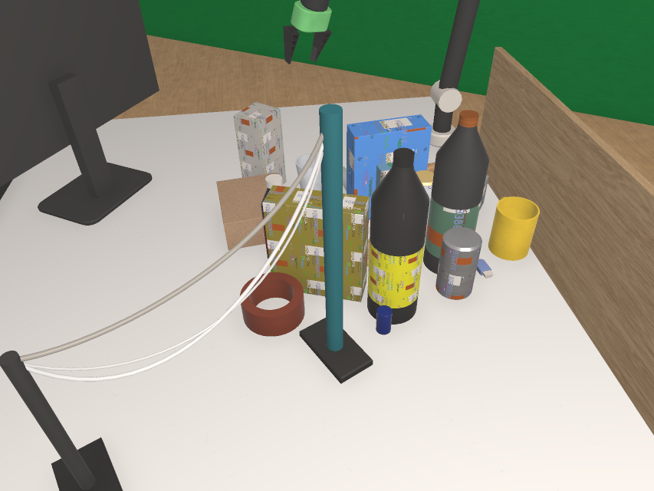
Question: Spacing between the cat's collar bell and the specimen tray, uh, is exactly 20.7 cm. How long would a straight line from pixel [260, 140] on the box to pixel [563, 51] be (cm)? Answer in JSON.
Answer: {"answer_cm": 245.4}

